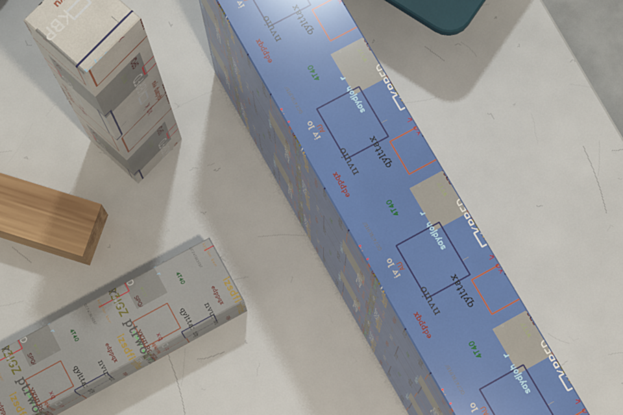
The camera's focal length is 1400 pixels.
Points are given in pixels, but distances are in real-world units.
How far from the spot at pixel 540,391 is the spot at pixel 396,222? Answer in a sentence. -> The Euclidean distance from the spot at pixel 396,222 to the spot at pixel 540,391 measures 107 millimeters.
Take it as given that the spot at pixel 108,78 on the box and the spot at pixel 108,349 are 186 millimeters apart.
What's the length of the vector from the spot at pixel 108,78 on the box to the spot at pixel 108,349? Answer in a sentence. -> A string stretched from the spot at pixel 108,78 on the box to the spot at pixel 108,349 would measure 186 millimeters.
